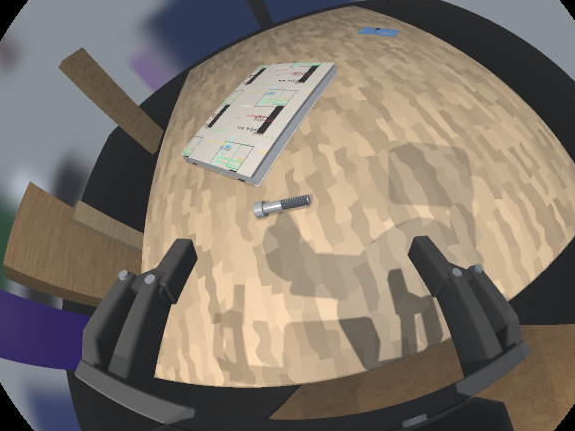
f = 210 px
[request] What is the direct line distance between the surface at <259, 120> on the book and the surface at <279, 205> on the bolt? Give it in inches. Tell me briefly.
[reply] approx 4.8in
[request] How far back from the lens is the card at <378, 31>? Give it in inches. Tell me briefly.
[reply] 12in from the camera.
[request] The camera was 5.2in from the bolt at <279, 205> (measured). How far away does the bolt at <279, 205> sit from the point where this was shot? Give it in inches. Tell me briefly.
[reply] Depth: 5.2in.
